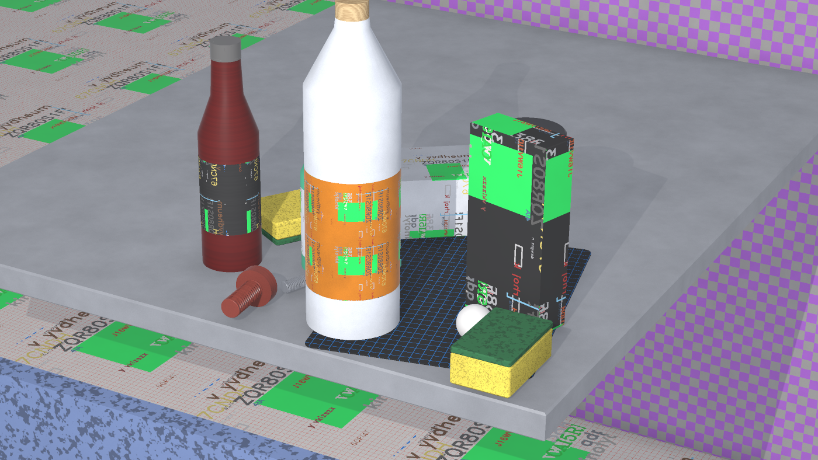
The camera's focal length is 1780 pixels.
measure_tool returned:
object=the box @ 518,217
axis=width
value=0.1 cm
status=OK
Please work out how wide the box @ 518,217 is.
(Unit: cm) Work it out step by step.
0.1 cm can't be right, so I'll go by the picture.
Depth ≈ 163.9 cm
Edge pixels: (467, 218), (569, 223)
Size in pixels = sqrt((569 - 467)^2 + (223 - 218)^2) = 102 px
Actual size = depth * size in pixels / focal length = 163.9 * 102 / 1780 = 9.4 cm
